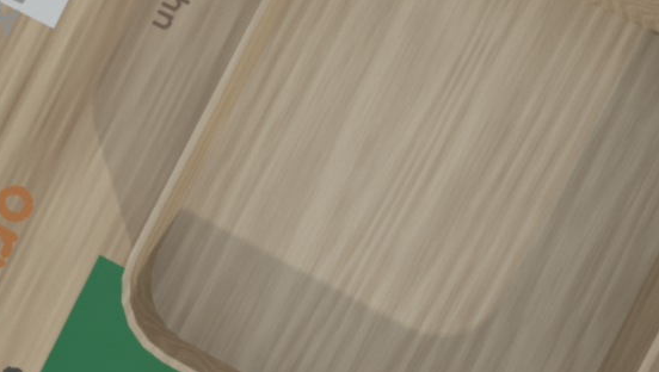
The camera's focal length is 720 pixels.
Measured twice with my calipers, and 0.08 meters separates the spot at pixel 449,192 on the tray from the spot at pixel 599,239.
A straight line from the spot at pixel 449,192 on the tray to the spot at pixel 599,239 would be 0.08 meters long.
